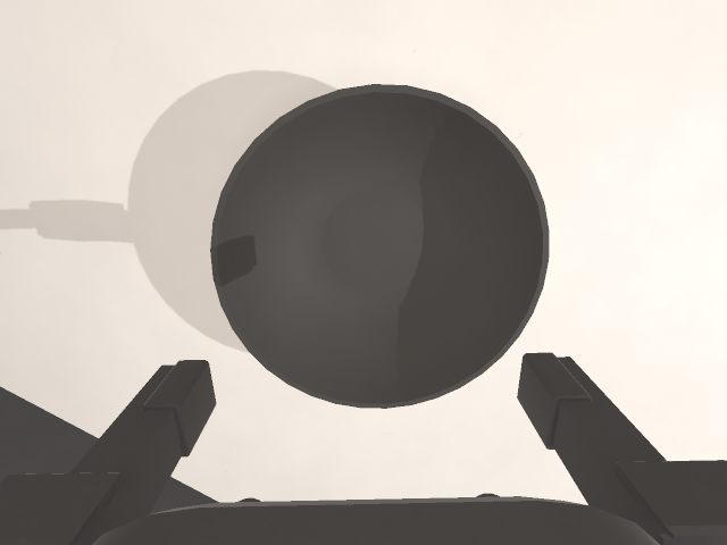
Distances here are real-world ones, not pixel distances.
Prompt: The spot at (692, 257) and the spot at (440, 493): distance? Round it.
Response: 24 cm

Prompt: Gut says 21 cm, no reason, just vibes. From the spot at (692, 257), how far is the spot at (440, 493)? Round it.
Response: 24 cm

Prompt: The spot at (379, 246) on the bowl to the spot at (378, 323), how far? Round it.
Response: 5 cm

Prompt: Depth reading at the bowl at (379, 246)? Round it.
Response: 23 cm

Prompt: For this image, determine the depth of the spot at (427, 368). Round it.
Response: 22 cm

